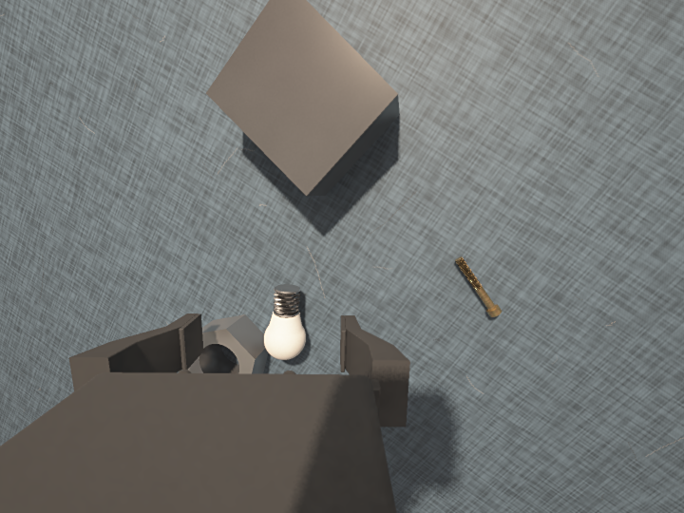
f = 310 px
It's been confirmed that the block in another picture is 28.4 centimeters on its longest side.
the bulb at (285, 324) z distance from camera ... 15.6 centimeters
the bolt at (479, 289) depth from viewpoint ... 14.7 centimeters
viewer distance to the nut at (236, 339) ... 16.2 centimeters
